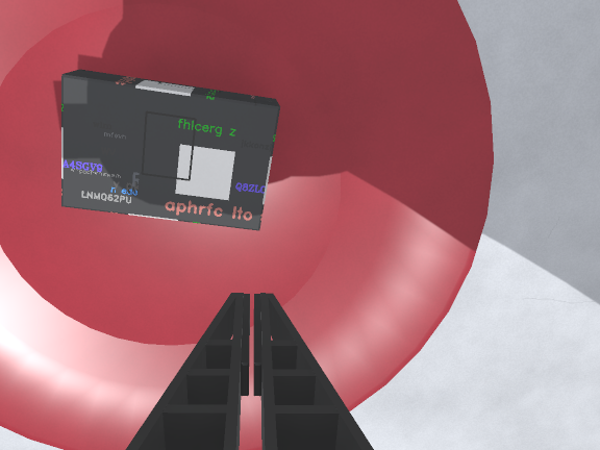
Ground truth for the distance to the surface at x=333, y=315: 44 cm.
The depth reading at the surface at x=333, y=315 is 44 cm.
